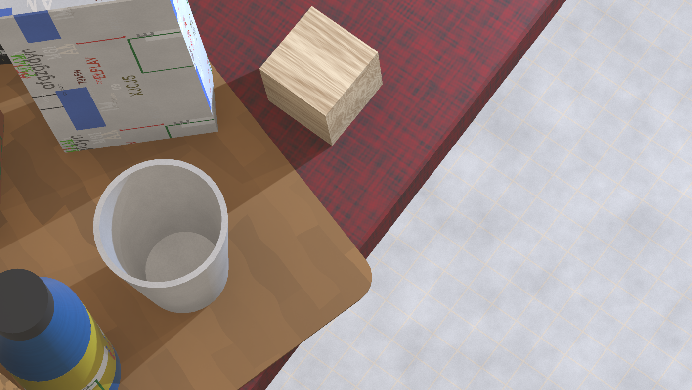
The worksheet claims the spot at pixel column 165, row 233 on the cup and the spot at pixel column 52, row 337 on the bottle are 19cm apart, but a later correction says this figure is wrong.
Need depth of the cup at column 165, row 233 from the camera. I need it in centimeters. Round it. Maybe 103cm.
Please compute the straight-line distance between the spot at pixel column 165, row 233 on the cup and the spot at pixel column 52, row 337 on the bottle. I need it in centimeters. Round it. The distance is about 14cm.
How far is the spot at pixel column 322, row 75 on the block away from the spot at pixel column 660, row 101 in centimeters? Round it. About 103cm.
